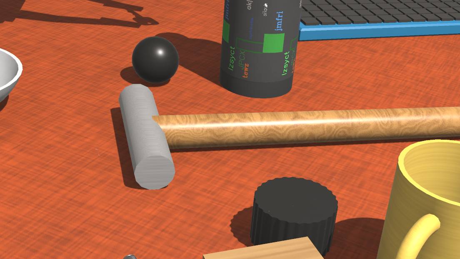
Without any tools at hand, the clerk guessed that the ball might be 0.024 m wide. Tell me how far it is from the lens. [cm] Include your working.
Physical size: about 3.9 cm
Endpoints: (132, 59), (178, 59)
Apparent size = 178 - 132 = 46 px
Focal length: about 720 px
Depth = focal length * physical size / apparent size = 720 * 3.9 / 46 = 61.0 cm
